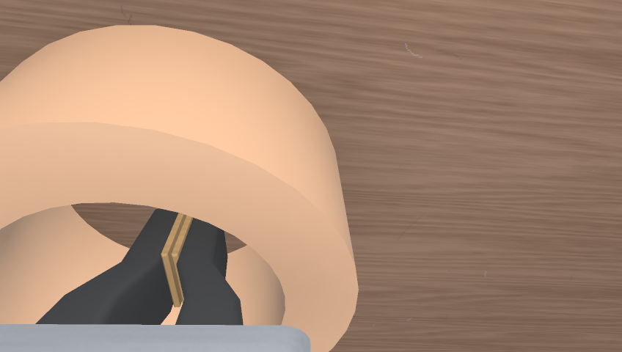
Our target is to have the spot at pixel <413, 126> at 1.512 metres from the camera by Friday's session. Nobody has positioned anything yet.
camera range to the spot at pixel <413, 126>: 0.137 metres
